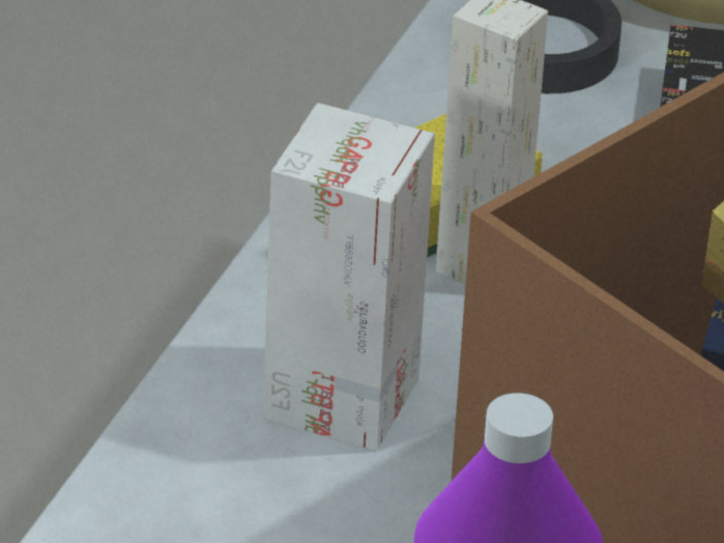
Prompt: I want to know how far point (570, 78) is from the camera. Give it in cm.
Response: Maybe 254 centimetres.

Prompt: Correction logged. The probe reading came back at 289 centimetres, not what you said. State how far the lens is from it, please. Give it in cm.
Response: According to the information above, 289 centimetres.

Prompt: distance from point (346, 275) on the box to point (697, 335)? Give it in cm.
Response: Straight line: 25 centimetres.

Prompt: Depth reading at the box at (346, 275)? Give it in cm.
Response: It's 251 centimetres away.

